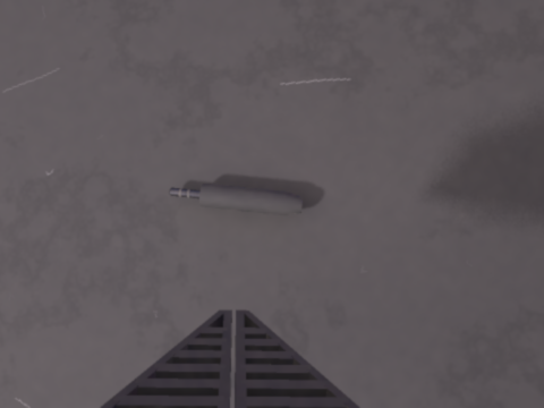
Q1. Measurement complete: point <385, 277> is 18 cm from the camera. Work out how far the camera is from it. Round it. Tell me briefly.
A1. The distance from the camera to point <385, 277> is 18 cm.

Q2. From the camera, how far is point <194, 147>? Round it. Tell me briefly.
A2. Measured from the camera, point <194, 147> is 19 cm away.

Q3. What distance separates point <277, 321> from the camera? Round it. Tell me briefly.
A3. The distance from the camera to point <277, 321> is 18 cm.

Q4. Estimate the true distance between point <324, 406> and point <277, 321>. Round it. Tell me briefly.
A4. Straight-line distance, point <324, 406> to point <277, 321>: 10 cm.

